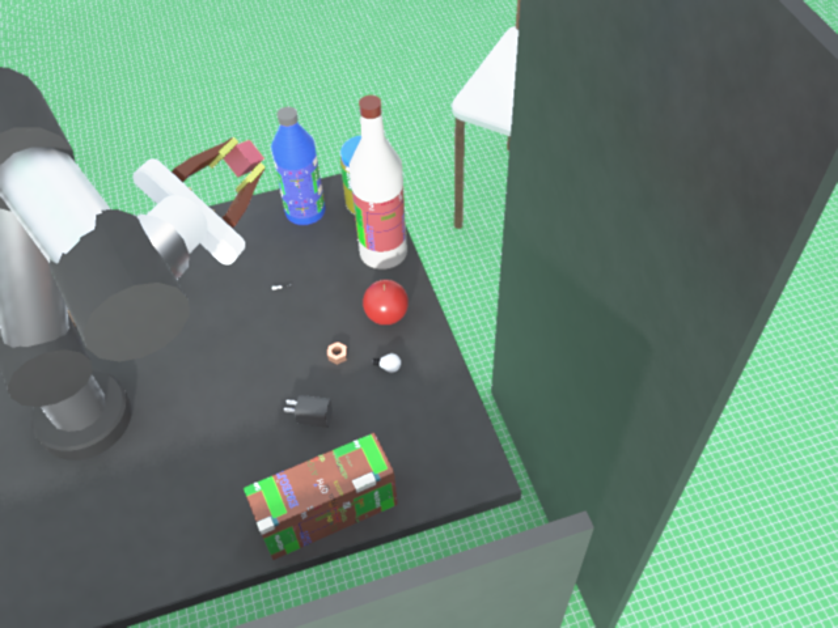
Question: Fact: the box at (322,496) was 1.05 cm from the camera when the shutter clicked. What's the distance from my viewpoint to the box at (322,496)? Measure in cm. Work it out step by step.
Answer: 1.05 cm can't be right, so I'll go by the picture.
True size ≈ 17.0 cm
Opposite edges: (258, 524), (391, 467)
Apparent size = √((391 - 258)² + (524 - 467)²) = 145 px
Focal length ≈ 870 px
Distance = focal length × true size / apparent size = 870 × 17.0 / 145 = 102.0 cm
